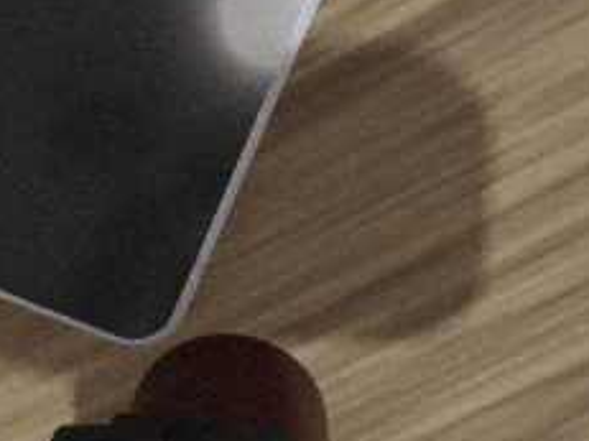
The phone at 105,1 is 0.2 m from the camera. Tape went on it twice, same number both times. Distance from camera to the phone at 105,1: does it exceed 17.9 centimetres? Yes
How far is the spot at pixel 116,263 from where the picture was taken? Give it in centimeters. 21.6 centimetres
